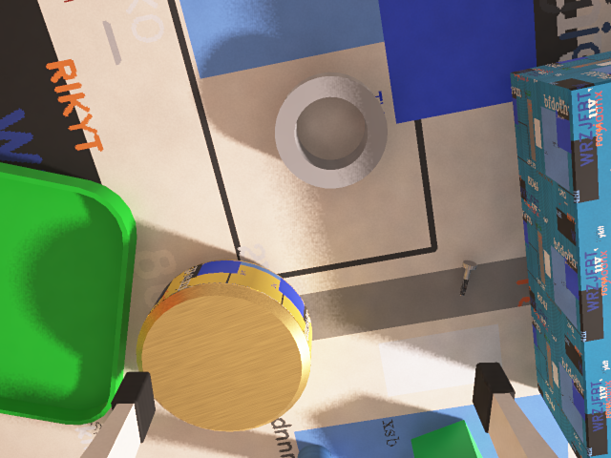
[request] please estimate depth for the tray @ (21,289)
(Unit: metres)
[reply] 0.289 metres.
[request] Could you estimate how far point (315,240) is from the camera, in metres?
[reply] 0.277 metres.
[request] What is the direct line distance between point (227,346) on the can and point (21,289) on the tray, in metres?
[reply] 0.117 metres.
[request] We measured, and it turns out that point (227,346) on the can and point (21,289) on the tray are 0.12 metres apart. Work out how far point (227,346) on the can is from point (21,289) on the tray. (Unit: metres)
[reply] 0.12 metres.
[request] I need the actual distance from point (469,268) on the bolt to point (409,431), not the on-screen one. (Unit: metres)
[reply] 0.114 metres.
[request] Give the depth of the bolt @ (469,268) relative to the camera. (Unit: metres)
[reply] 0.278 metres.
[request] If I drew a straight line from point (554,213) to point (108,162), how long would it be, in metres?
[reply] 0.209 metres.
